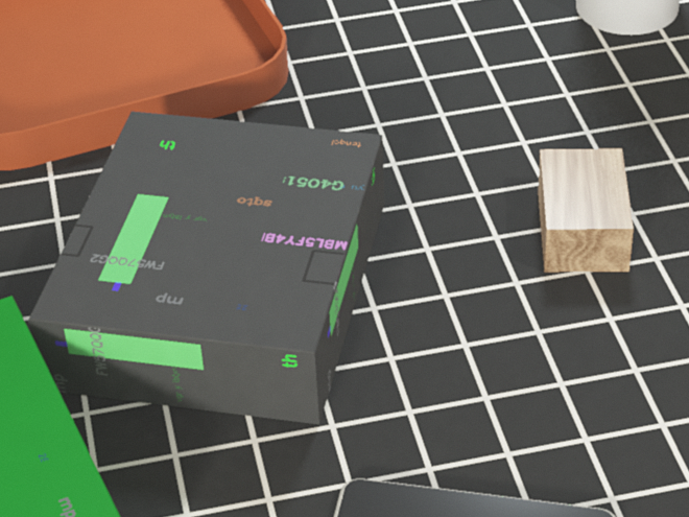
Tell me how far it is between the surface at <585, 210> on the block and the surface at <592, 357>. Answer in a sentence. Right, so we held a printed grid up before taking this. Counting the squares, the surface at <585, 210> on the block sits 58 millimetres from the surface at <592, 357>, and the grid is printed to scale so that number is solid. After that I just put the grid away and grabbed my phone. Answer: The straight-line distance between the surface at <585, 210> on the block and the surface at <592, 357> is 58 millimetres.
